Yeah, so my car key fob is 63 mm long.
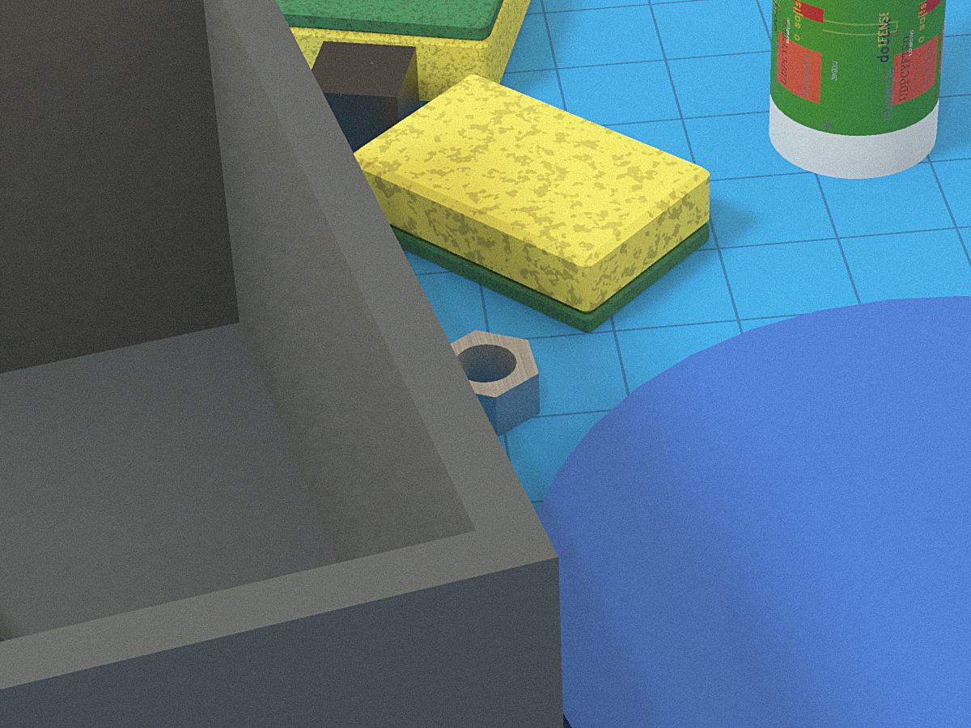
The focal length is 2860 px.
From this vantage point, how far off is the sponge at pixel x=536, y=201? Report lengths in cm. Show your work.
Actual size: about 9.4 cm
Opposite edges: (374, 139), (677, 263)
Size in the image = sqrt((677 - 374)^2 + (263 - 139)^2) = 327 px
Distance = focal length * actual size / size in the image = 2860 * 9.4 / 327 = 82.2 cm
